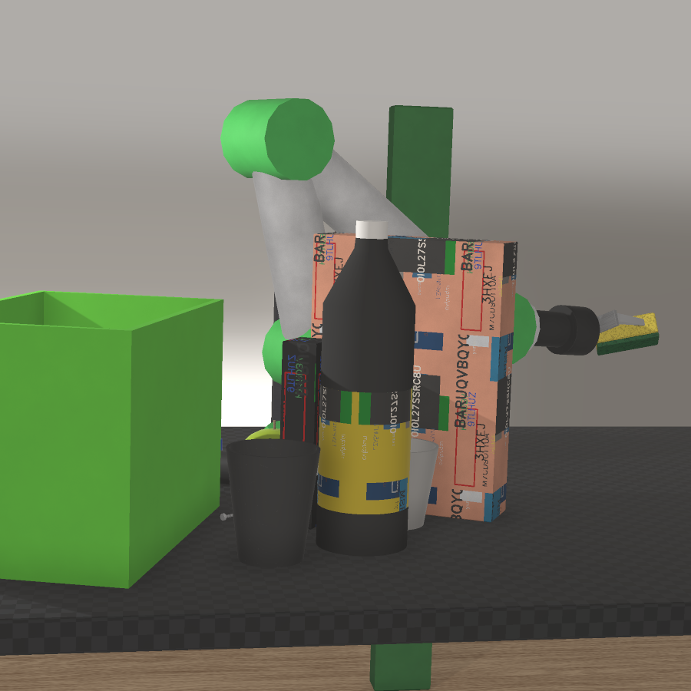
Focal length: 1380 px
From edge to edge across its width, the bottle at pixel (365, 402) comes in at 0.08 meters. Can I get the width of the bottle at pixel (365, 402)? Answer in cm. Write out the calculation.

Real span = 8.0 cm (given)
There's nothing to calculate: the width is 8.0 cm.
